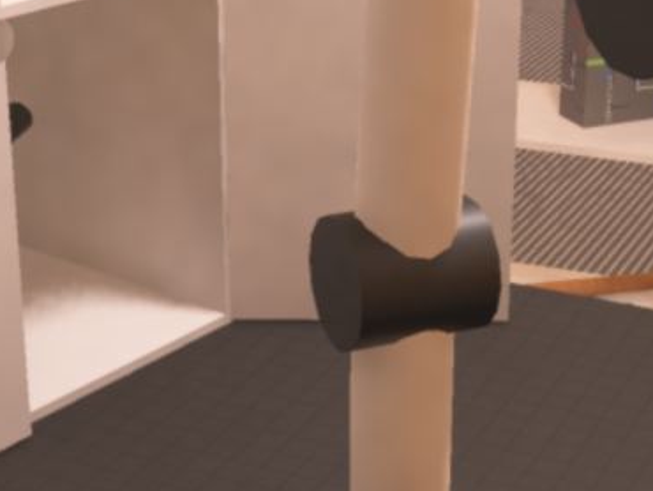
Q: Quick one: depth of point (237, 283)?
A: About 111.9 cm
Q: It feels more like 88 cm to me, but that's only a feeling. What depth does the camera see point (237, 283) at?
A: About 111.9 cm
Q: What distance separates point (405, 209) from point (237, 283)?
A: About 41.6 cm
